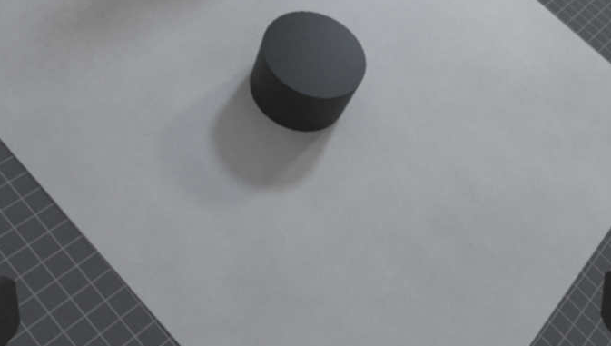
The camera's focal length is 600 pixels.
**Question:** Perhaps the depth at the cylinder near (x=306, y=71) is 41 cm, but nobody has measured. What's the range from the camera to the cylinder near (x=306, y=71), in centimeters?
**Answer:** 30.5 cm

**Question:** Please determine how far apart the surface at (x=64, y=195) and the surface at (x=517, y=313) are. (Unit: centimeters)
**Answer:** 23.1 cm

